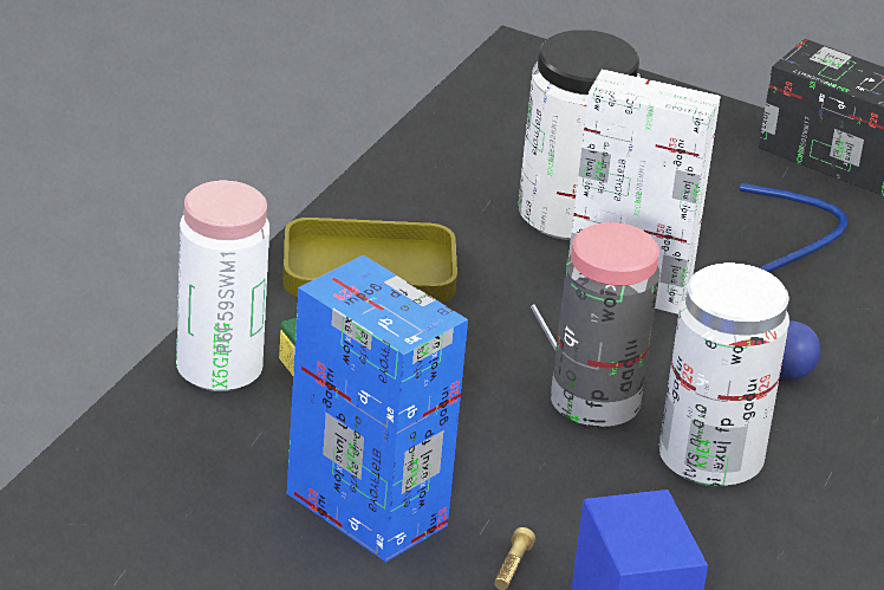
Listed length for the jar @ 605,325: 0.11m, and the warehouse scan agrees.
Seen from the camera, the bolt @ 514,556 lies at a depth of 1.52m.
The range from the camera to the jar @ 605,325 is 1.57m.
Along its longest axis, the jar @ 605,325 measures 0.11m.
